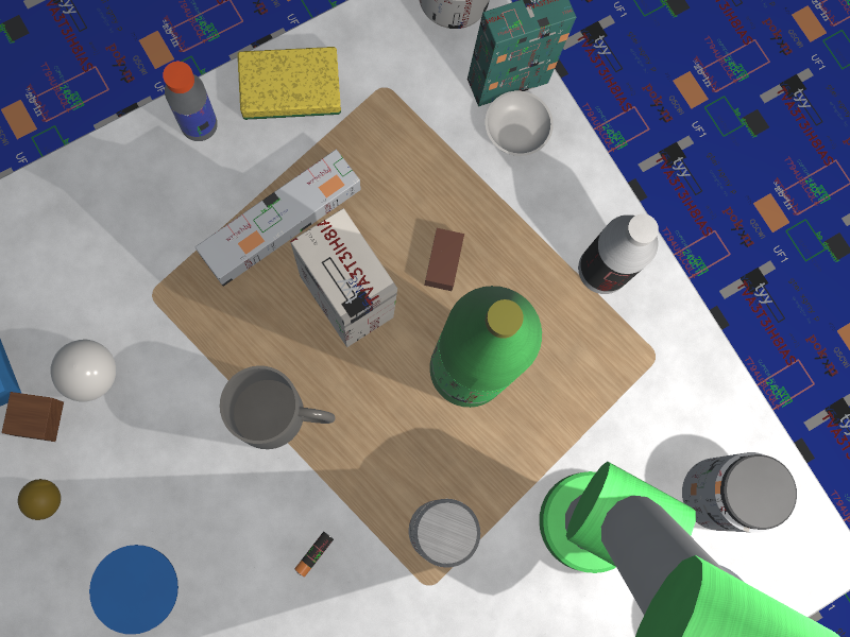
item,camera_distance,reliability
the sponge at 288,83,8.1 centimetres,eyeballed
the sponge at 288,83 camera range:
118.3 centimetres.
